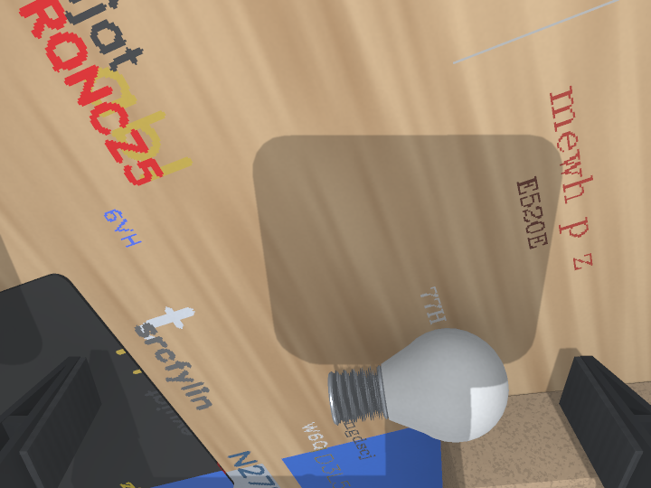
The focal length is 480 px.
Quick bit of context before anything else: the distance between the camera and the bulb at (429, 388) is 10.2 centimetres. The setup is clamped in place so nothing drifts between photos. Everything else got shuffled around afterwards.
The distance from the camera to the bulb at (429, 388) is 10.2 centimetres.
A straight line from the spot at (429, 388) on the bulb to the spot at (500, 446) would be 3.4 centimetres long.
